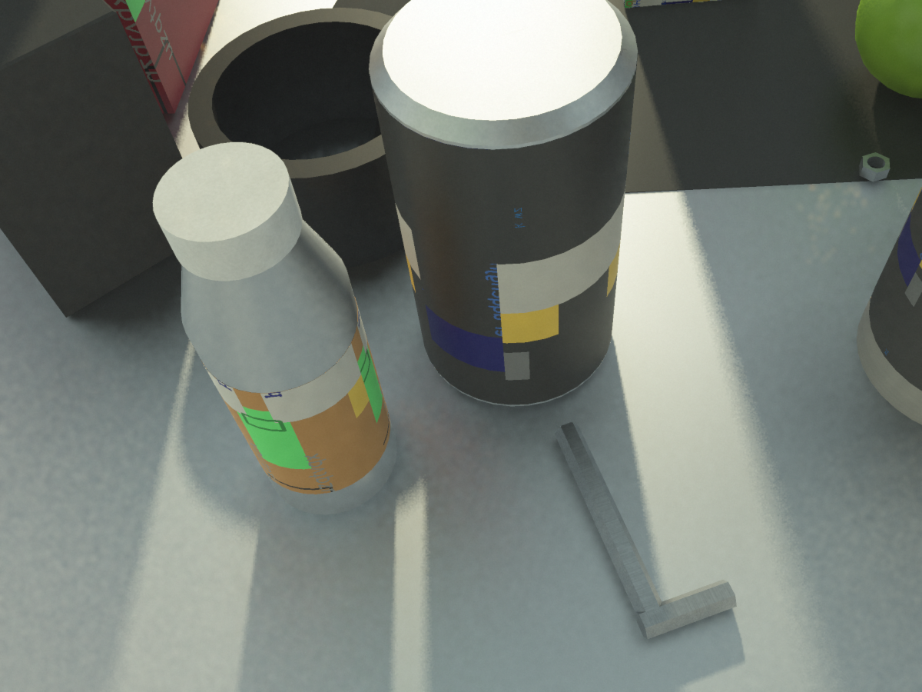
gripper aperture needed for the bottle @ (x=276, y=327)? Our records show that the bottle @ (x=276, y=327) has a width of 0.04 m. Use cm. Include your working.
Physical size ≈ 4.0 cm, as given
So the width is 4.0 cm.
